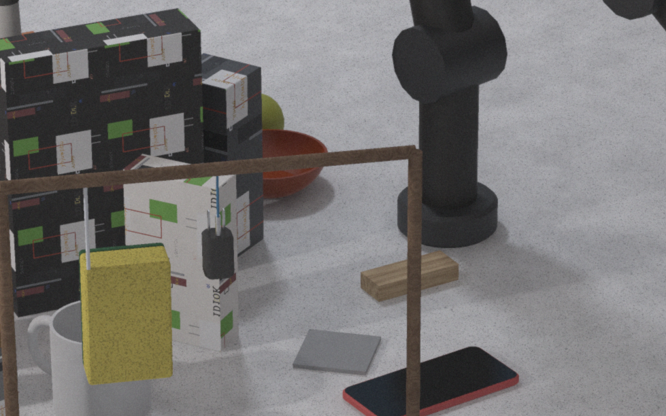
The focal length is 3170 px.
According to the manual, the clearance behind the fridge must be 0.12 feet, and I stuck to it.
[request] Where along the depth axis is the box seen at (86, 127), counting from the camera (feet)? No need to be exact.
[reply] 10 feet.
